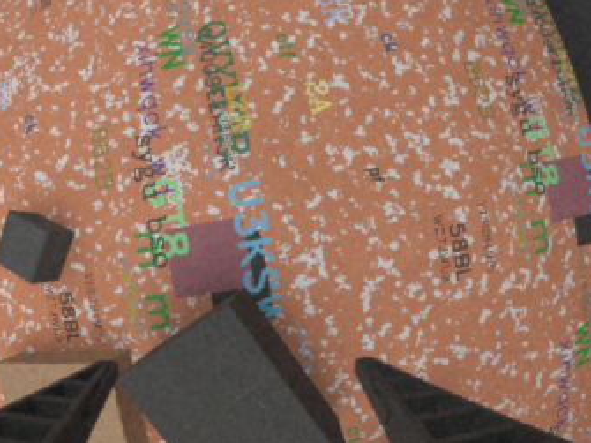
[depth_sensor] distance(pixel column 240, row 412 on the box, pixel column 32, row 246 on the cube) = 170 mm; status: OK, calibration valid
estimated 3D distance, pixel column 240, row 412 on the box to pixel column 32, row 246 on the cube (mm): 170
